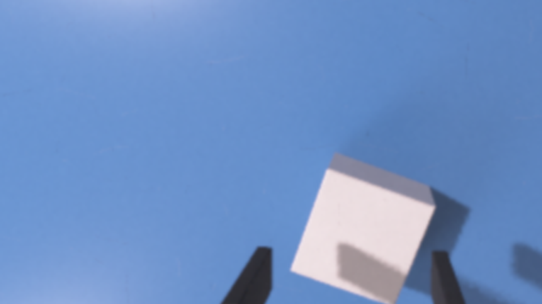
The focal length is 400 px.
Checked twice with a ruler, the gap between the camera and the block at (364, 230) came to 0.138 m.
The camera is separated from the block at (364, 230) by 0.138 m.
